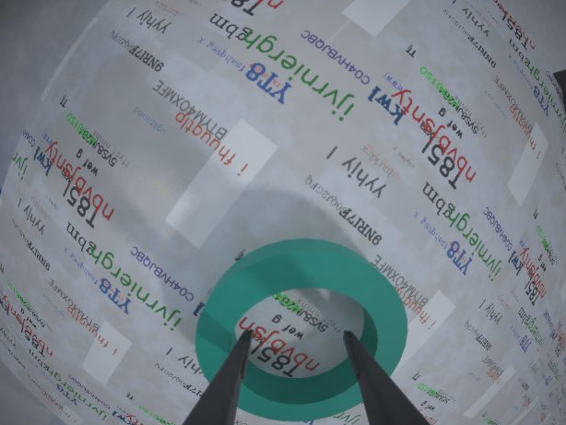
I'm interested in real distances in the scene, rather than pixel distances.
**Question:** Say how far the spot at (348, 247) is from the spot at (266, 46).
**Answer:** 11.6 cm

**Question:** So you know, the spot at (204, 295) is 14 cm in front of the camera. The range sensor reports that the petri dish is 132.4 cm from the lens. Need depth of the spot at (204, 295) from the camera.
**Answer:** 14 cm

